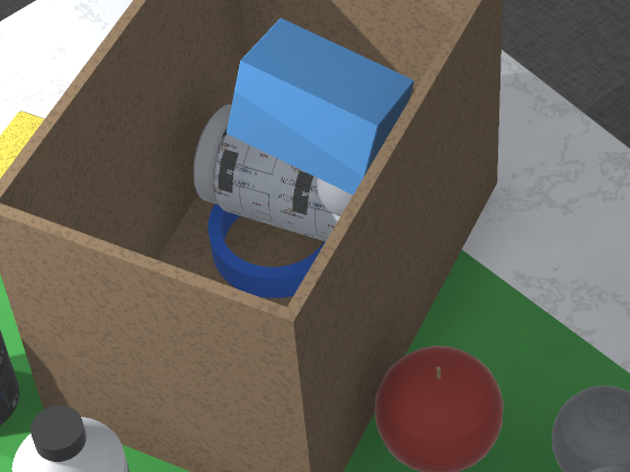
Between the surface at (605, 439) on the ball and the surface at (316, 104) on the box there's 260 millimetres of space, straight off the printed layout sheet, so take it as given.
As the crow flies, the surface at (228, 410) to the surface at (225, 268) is 176 millimetres.
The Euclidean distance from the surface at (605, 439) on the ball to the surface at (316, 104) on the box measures 260 millimetres.
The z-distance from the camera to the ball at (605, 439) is 1087 millimetres.
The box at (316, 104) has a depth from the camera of 1076 millimetres.
